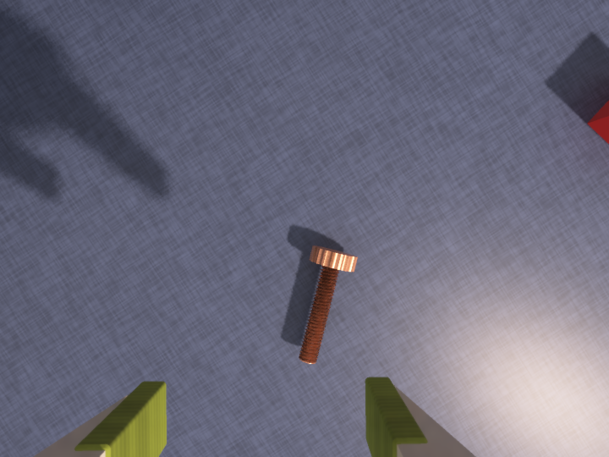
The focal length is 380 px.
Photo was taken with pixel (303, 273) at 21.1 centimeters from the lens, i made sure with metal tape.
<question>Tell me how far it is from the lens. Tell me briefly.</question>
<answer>You said it's 21.1 centimeters.</answer>
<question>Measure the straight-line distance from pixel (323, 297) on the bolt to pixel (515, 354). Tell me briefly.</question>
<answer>It comes to 11.4 centimeters.</answer>
